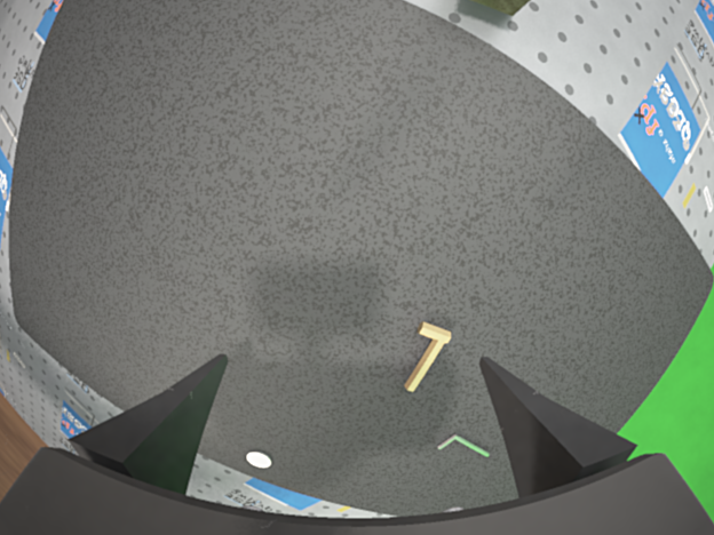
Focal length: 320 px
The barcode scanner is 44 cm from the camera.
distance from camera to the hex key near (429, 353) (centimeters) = 16.4
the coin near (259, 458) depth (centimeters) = 20.2
